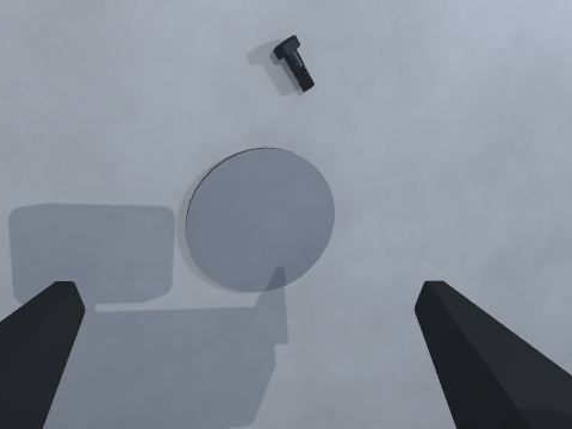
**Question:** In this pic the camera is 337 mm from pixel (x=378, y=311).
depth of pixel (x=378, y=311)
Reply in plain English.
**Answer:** That's 337 mm.

